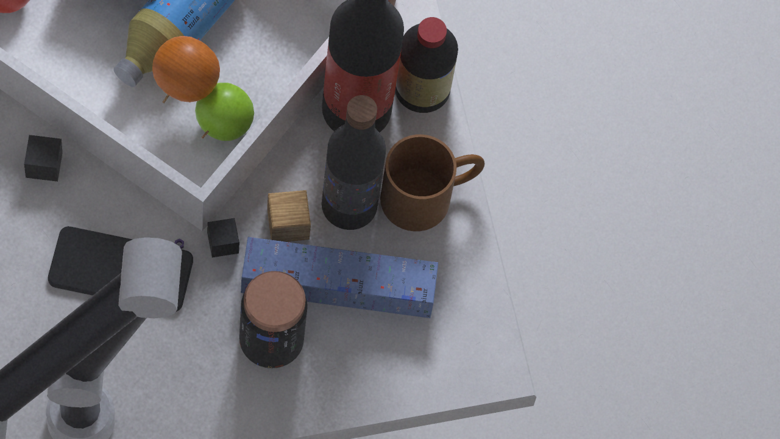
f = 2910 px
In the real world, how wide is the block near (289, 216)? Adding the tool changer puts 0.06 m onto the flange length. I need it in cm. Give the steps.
Depth ≈ 304.8 cm
Edges: (268, 218), (309, 214)
Apparent span = sqrt((309 - 268)^2 + (218 - 214)^2) = 41 px
True span = depth * apparent span / focal length = 304.8 * 41 / 2910 = 4.3 cm
